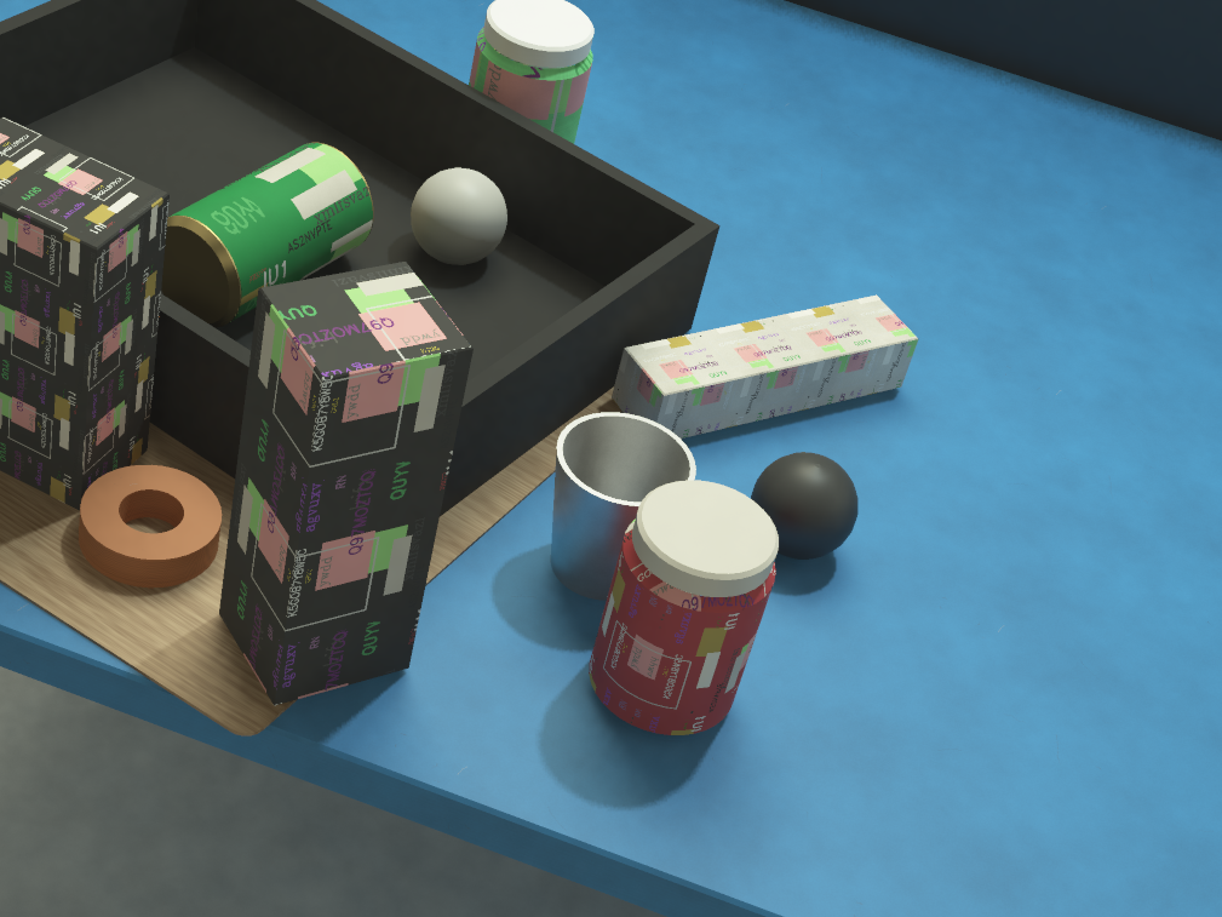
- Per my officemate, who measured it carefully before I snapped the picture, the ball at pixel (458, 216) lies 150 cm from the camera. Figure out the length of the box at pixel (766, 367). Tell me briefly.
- 21 cm.
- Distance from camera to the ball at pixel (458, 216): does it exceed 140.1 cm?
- Yes
